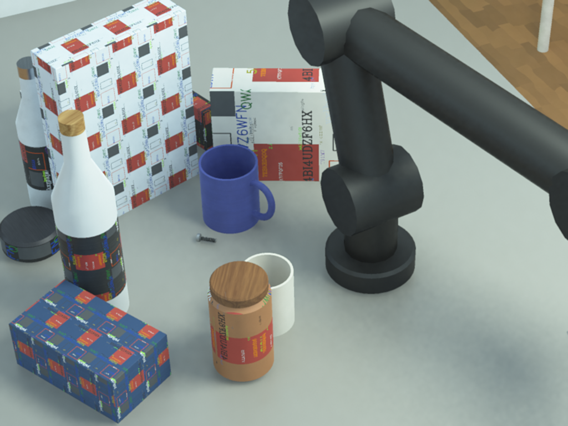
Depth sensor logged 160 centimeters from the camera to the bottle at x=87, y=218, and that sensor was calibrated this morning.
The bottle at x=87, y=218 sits 160 centimeters from the camera.
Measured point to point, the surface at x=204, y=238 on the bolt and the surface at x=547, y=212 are 47 centimeters apart.
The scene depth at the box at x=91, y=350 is 158 centimeters.
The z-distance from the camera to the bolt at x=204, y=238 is 183 centimeters.
